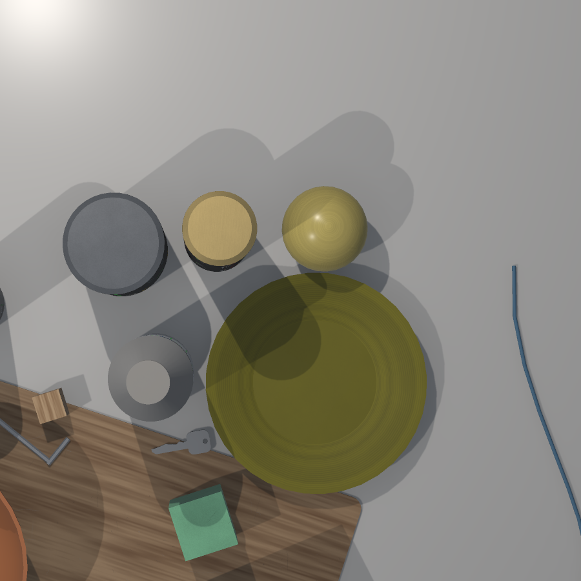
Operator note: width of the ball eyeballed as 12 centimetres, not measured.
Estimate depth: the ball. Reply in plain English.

Seen from the camera, the ball lies at a depth of 95 centimetres.

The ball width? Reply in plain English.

The ball measures 6.5 centimetres across.

